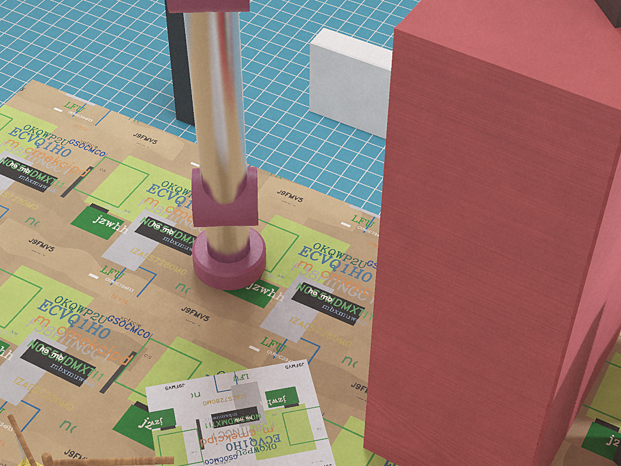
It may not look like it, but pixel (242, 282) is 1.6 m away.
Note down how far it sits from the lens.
1.6 m
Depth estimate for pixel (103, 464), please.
1 m
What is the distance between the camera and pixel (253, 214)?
1.517 m
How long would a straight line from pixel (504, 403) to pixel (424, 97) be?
0.383 m
